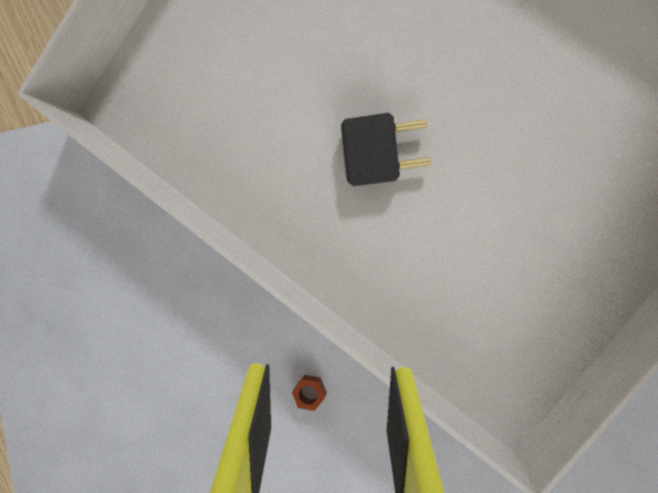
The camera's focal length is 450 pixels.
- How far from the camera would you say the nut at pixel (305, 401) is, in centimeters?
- 24.7 centimetres
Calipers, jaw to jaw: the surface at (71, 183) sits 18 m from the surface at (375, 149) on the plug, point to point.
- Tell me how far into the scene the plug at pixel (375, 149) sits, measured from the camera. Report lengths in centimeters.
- 22.3 centimetres
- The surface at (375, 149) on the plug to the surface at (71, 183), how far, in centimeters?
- About 18.2 centimetres, going by the photo. Is 18 m a typo?
